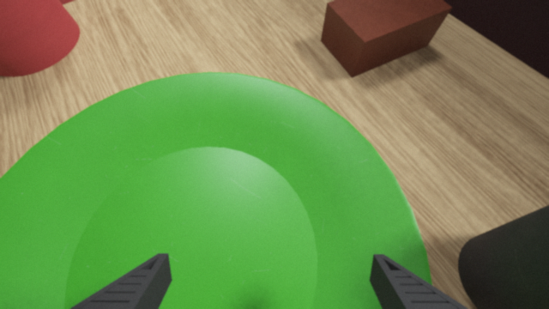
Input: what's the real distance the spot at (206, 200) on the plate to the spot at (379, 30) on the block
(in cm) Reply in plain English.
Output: A straight line from the spot at (206, 200) on the plate to the spot at (379, 30) on the block would be 18.2 cm long.
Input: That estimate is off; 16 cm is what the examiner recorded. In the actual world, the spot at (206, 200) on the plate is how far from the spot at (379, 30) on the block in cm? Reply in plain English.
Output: The direct distance between the spot at (206, 200) on the plate and the spot at (379, 30) on the block works out to 16 cm.
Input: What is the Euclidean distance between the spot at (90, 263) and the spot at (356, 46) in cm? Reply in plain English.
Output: Taking depth into account, the spot at (90, 263) and the spot at (356, 46) are 21.1 cm apart.
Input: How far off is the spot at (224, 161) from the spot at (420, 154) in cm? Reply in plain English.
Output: Measured in 3D, the distance from the spot at (420, 154) to the spot at (224, 161) is 12.9 cm.
